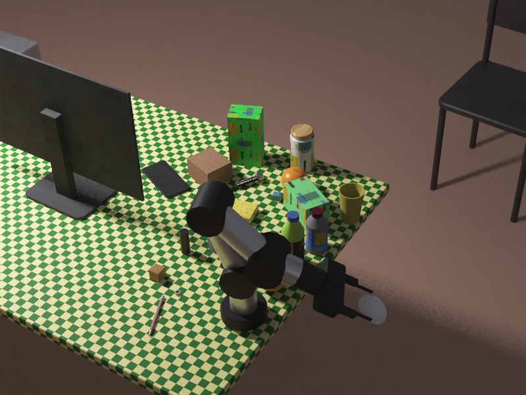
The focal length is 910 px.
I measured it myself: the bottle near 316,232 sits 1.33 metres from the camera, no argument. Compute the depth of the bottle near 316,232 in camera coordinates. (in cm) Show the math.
Distance from the camera = 133.0 cm (your figure)
There's nothing to calculate: the depth is 133.0 cm.
